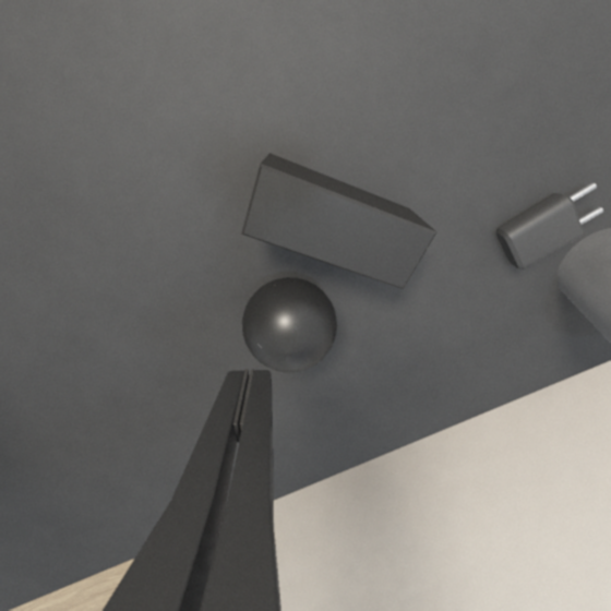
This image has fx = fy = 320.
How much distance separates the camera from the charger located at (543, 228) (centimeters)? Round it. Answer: Approximately 20 centimeters.
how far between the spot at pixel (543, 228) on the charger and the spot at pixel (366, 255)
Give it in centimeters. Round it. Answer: Approximately 13 centimeters.
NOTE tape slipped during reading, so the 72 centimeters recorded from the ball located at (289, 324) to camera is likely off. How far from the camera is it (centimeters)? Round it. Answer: Approximately 19 centimeters.
